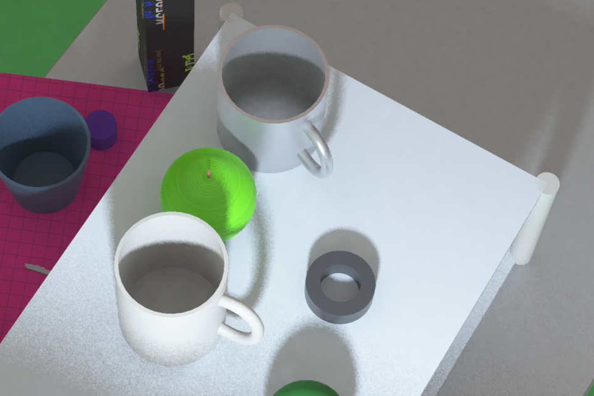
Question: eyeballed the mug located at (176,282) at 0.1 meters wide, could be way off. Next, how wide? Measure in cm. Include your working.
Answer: Depth ≈ 154.6 cm
Opposite edges: (118, 305), (227, 272)
Size in the image = sqrt((227 - 118)^2 + (305 - 272)^2) = 114 px
Focal length ≈ 2040 px
Real size = depth * size in the image / focal length = 154.6 * 114 / 2040 = 8.6 cm
